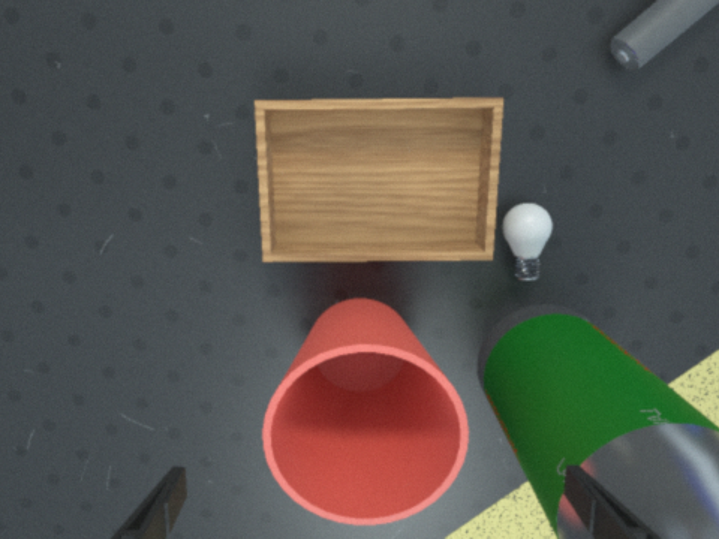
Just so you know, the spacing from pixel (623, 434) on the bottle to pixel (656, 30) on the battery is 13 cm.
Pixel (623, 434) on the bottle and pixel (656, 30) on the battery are 13 cm apart.
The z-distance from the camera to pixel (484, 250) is 19.1 cm.
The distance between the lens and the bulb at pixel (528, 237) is 19.1 cm.
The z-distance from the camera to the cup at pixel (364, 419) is 20.4 cm.
